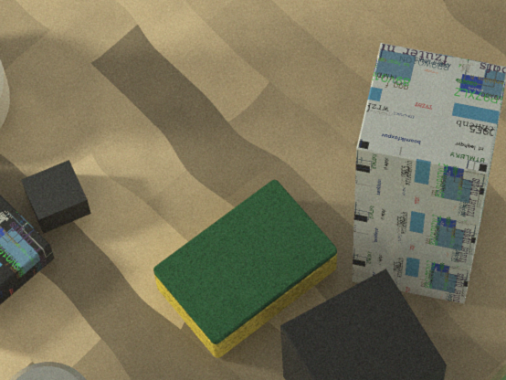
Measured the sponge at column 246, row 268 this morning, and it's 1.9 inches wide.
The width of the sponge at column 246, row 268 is 1.9 inches.
